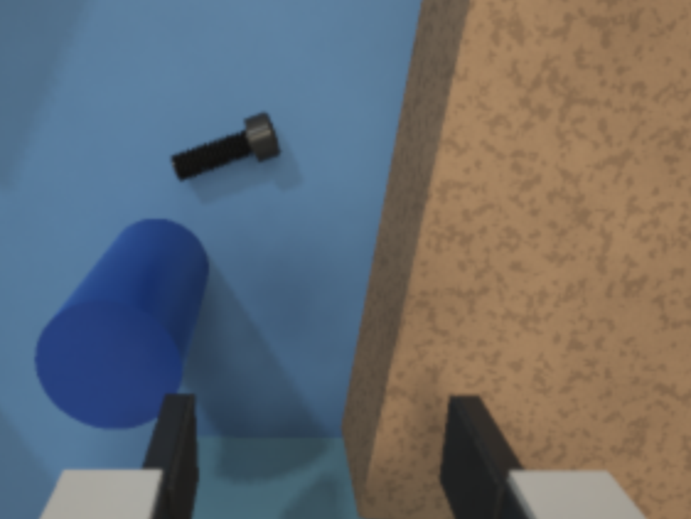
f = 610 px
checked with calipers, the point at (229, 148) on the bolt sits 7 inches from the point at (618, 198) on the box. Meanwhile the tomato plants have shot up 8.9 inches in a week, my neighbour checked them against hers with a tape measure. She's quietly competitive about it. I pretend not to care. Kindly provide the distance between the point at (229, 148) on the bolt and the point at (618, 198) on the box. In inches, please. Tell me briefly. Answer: It comes to 7 inches.
